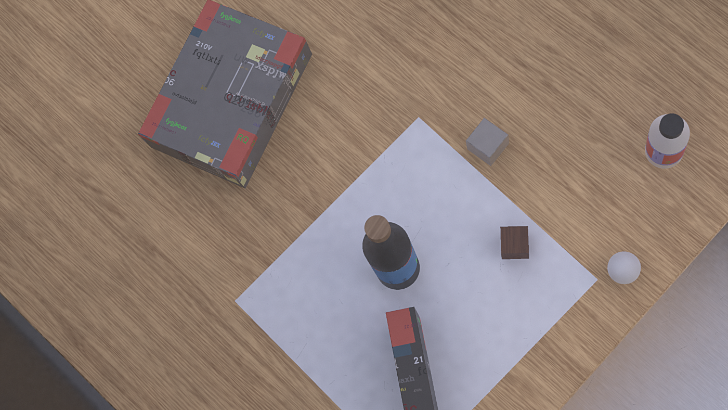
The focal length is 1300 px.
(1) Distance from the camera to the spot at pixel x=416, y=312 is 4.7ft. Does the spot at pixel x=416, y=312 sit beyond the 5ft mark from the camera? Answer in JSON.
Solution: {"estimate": false}
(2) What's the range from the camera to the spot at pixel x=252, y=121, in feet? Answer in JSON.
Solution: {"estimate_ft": 5}
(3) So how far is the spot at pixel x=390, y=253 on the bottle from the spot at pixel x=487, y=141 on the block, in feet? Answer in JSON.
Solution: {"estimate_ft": 0.7}
